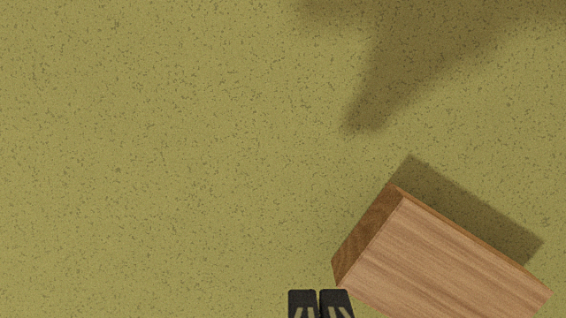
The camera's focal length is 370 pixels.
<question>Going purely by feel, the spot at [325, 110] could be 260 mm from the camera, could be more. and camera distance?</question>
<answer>approx. 193 mm</answer>
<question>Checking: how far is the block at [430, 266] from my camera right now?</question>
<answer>approx. 180 mm</answer>
